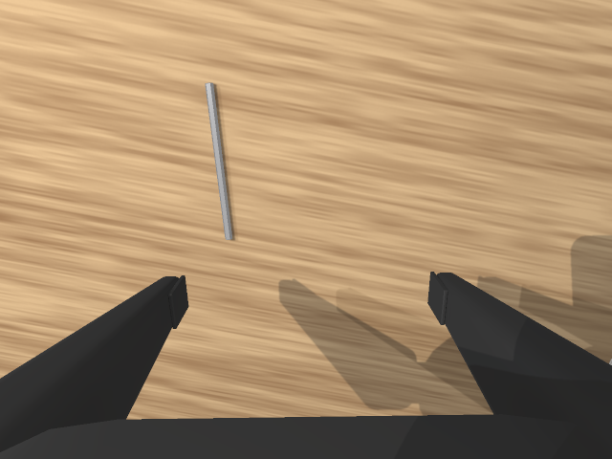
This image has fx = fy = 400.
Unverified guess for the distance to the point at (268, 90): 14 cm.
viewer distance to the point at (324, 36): 15.7 cm.
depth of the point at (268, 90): 16.4 cm.
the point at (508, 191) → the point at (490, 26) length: 6.8 cm.
